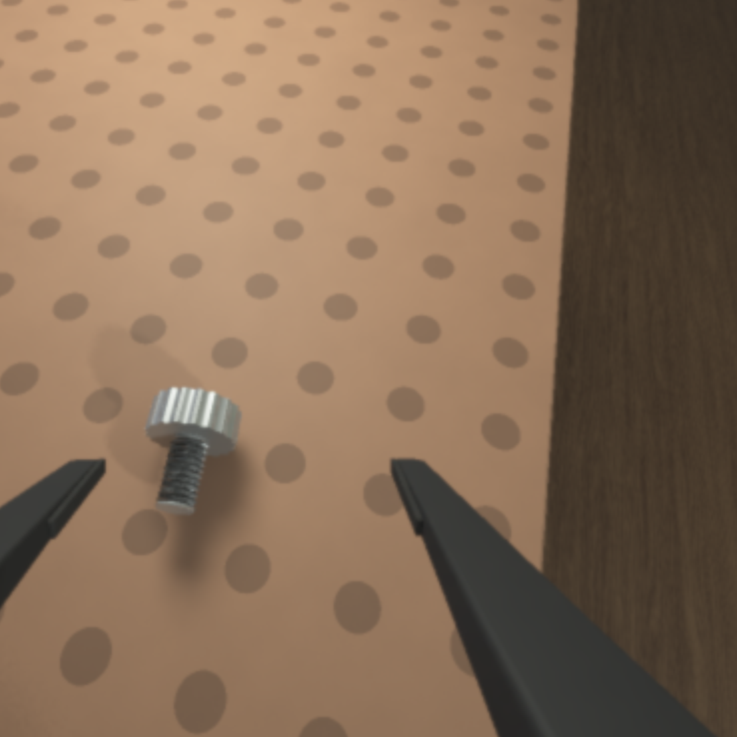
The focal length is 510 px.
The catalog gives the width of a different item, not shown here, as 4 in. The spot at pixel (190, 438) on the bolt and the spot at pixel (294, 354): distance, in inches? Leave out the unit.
4

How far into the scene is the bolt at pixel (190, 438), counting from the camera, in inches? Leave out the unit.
10

